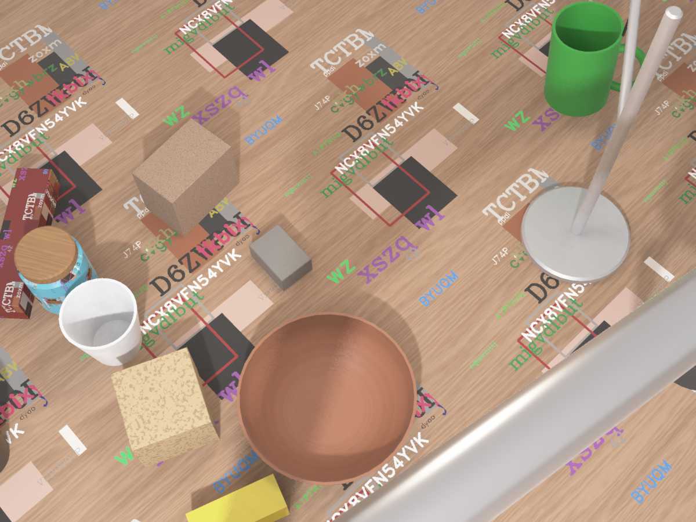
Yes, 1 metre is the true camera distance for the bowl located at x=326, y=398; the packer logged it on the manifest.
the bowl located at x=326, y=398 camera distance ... 1 metre
